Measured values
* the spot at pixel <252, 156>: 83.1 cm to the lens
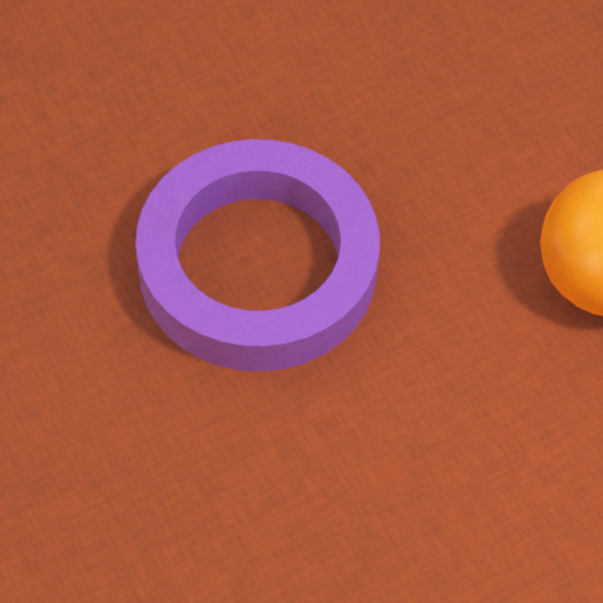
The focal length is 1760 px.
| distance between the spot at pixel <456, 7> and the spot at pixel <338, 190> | 14.7 cm |
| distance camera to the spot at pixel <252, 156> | 83.1 cm |
